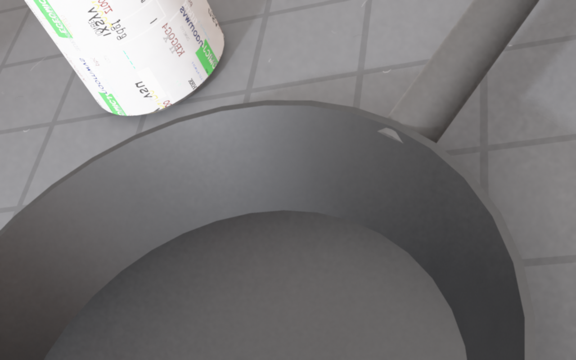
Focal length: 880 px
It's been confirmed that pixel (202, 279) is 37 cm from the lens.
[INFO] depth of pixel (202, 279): 37 cm
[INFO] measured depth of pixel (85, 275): 38 cm
